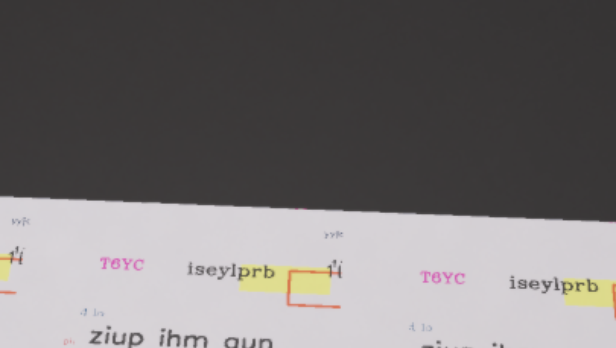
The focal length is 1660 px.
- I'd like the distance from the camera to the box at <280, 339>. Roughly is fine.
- The box at <280, 339> sits about 36 centimetres away.
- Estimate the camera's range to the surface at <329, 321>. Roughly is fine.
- Roughly 36 centimetres.
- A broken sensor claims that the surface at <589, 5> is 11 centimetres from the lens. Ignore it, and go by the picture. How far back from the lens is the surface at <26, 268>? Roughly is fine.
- About 37 centimetres from the camera.
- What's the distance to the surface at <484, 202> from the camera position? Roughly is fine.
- About 43 centimetres from the camera.
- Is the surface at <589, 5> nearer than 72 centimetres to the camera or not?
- Yep.
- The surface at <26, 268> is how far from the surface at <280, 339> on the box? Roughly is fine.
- It comes to 6 centimetres.
